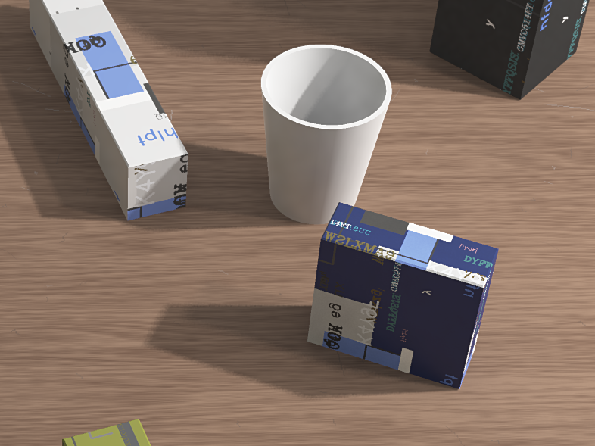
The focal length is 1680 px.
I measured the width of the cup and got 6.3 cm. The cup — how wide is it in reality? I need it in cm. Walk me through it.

Physical size ~ 6.3 cm (from the question)
There's nothing to calculate: the width is 6.3 cm.
